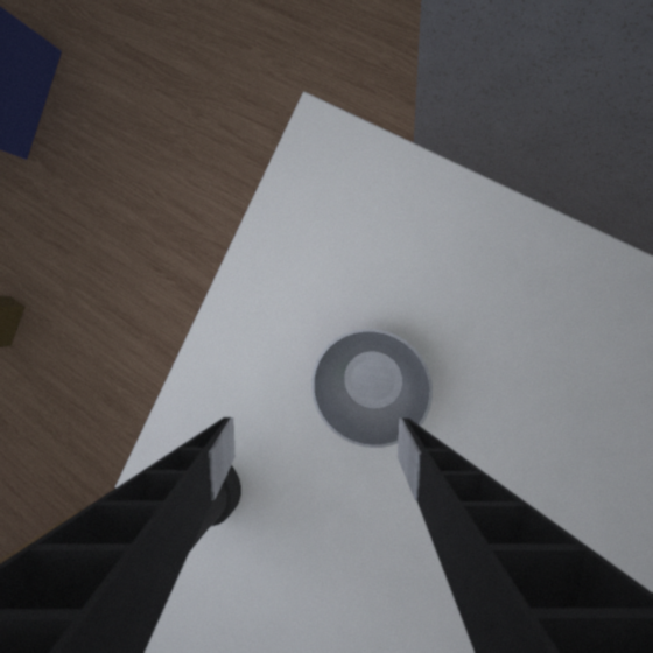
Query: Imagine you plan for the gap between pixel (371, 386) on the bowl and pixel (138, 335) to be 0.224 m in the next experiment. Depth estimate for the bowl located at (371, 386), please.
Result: Roughly 0.348 m.
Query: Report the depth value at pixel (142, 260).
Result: Roughly 1.24 m.
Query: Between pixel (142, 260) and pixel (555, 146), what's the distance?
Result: Roughly 1.337 m.
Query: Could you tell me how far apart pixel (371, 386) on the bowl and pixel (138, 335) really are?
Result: Roughly 1.23 m.
